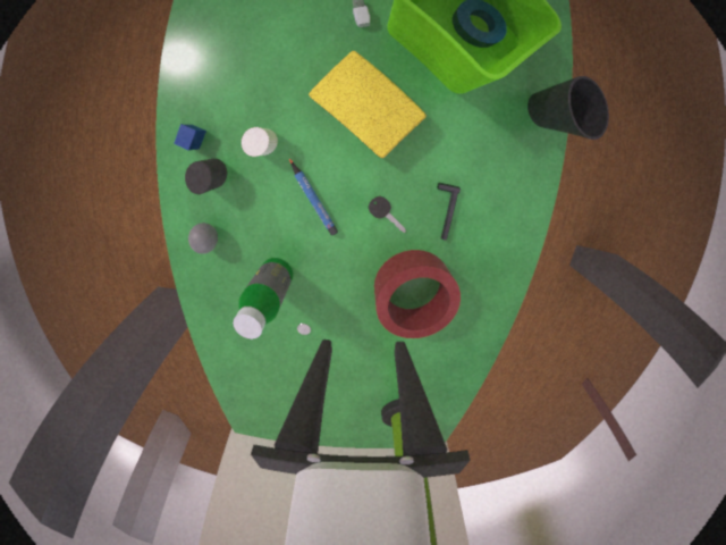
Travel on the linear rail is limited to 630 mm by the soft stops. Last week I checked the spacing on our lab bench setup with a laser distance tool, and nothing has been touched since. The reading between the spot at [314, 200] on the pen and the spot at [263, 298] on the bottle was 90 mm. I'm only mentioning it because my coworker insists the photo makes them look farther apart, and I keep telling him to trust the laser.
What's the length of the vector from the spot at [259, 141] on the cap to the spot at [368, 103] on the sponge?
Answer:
87 mm
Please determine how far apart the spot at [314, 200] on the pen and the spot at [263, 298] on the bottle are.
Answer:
90 mm
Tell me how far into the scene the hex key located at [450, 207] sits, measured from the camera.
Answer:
219 mm
